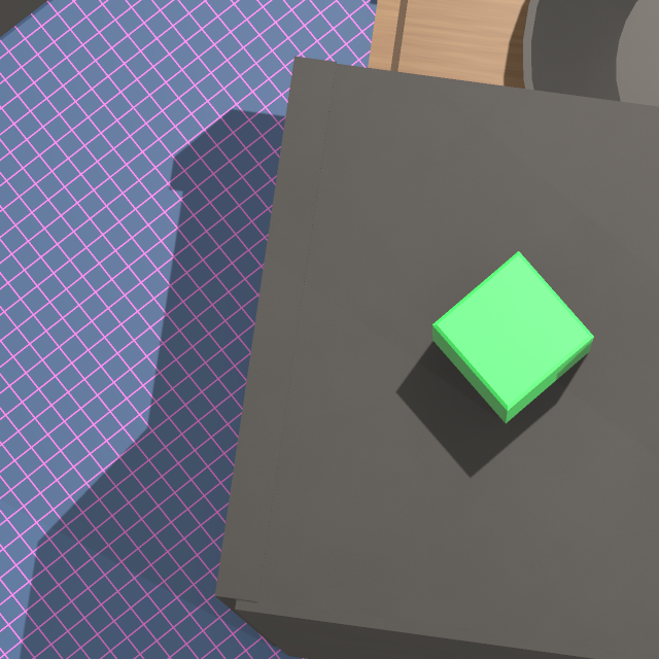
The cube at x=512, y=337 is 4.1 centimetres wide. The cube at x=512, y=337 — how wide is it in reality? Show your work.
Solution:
Physical size ≈ 4.1 cm (from the question)
No estimate is needed, so the answer is 4.1 cm.
